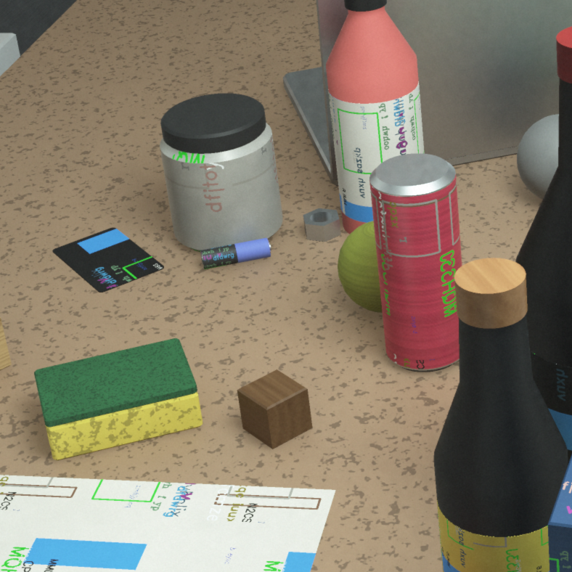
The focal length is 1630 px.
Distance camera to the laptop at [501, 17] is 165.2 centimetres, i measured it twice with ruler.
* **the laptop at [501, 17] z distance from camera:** 165.2 centimetres.
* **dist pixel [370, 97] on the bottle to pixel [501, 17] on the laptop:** 19.9 centimetres.
